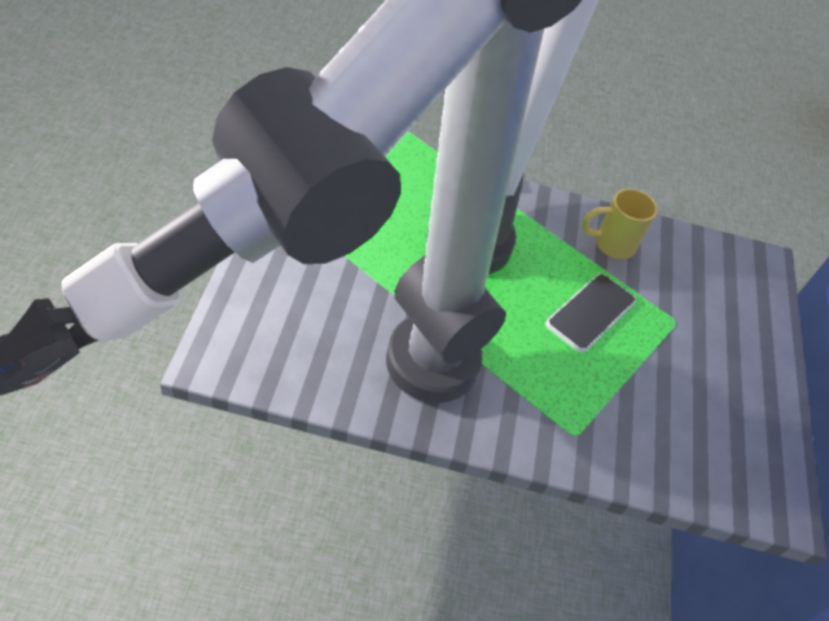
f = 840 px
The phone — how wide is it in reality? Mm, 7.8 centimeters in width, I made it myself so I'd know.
7.8 centimeters
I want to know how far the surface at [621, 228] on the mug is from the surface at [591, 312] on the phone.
16 centimeters
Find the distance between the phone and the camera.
135.3 centimeters
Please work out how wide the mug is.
9 centimeters
